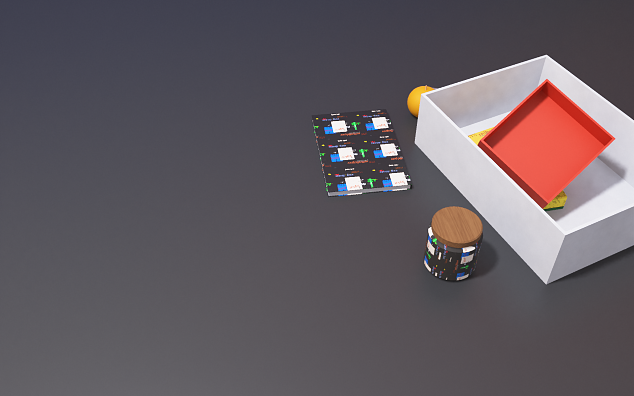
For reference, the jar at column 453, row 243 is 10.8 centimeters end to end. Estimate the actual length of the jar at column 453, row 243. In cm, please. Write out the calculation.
True size = 10.8 cm (as stated)
Answer: 10.8 cm
